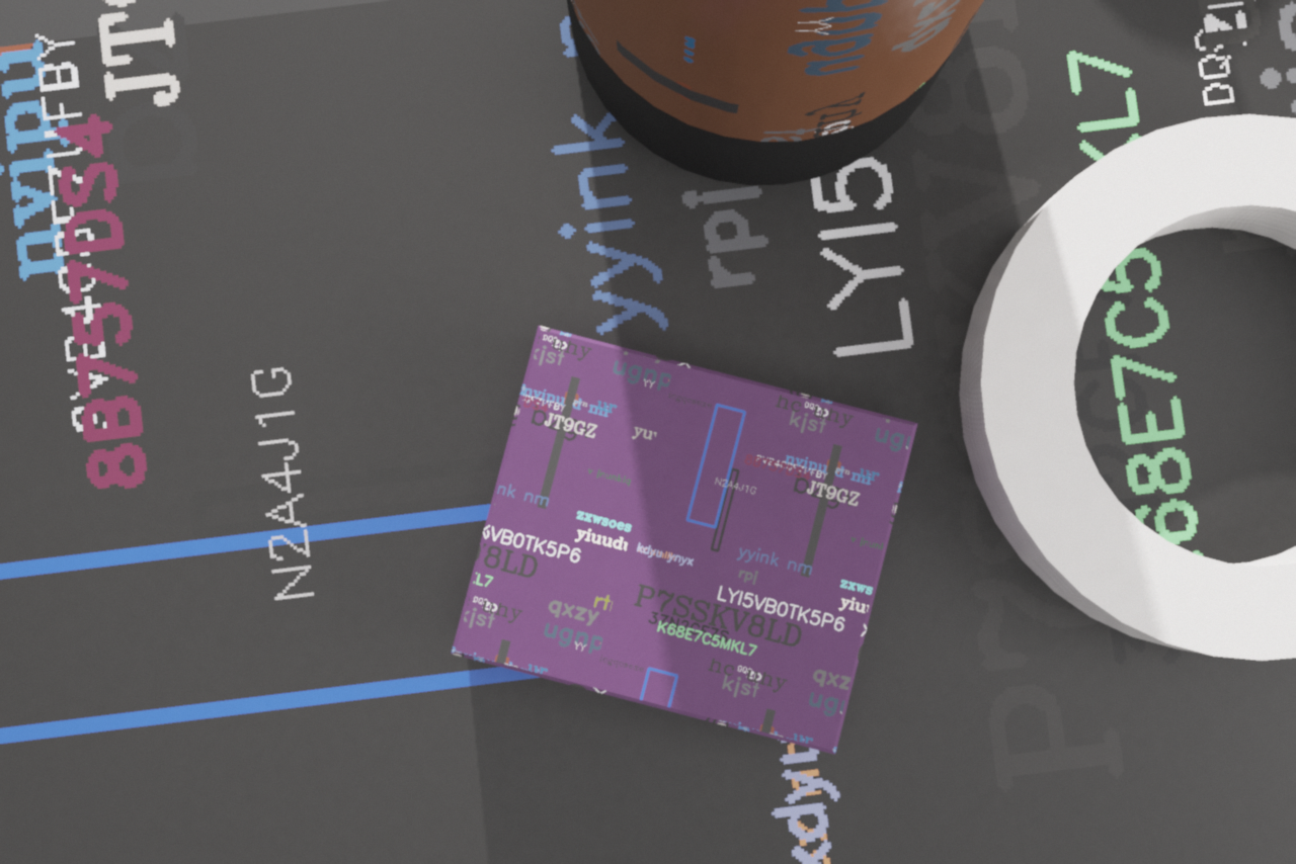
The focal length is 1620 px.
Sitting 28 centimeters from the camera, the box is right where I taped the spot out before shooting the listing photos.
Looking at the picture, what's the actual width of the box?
~7 centimeters.
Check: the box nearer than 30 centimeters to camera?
Yes.
